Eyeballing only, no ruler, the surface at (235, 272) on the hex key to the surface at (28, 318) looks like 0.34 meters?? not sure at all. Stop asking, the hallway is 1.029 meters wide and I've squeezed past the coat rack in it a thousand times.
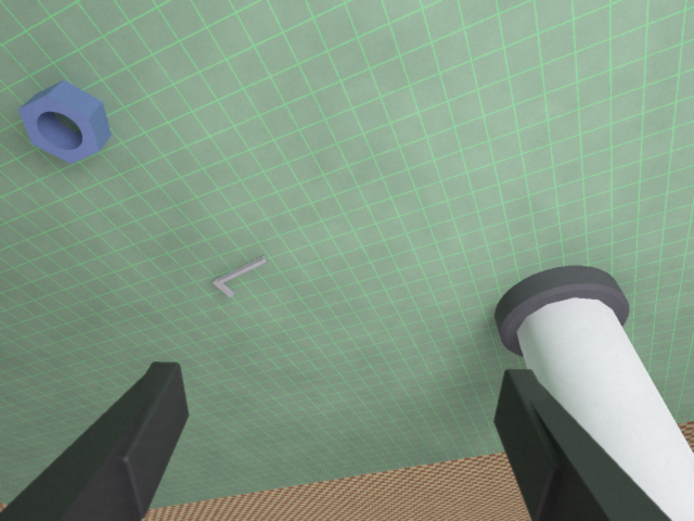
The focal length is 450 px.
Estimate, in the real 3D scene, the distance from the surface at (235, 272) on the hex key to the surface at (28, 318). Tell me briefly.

Just about 0.18 meters.

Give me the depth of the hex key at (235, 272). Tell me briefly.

Close to 0.305 meters.

